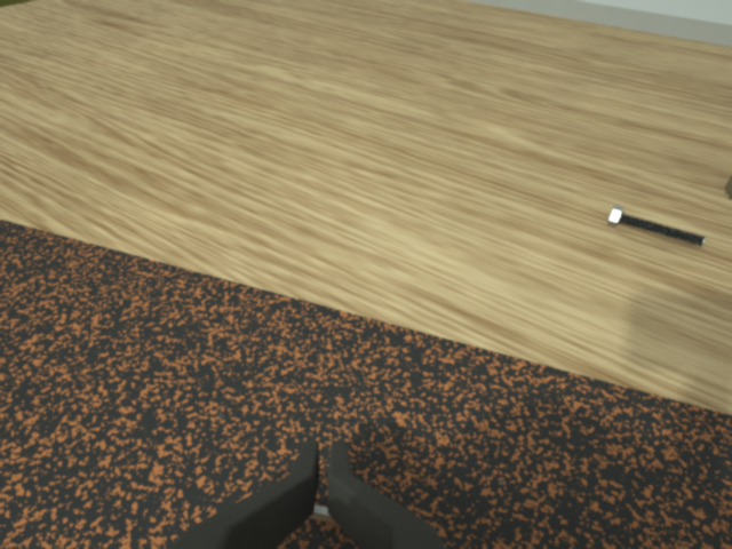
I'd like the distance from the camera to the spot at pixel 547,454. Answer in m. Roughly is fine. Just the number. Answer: 0.17
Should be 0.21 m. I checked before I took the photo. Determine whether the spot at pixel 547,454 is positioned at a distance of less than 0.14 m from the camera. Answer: nope
